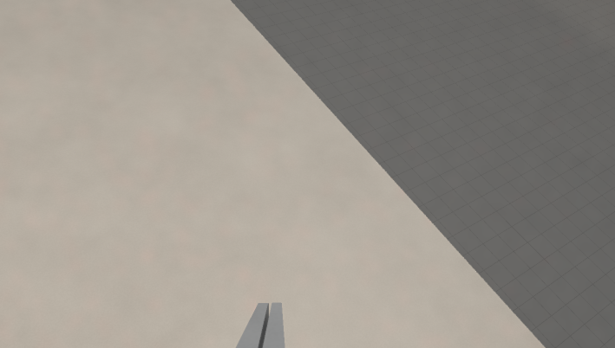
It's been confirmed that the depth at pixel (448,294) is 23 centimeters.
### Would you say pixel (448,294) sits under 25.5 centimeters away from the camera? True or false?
true

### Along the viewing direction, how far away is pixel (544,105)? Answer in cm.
112.2 centimeters.

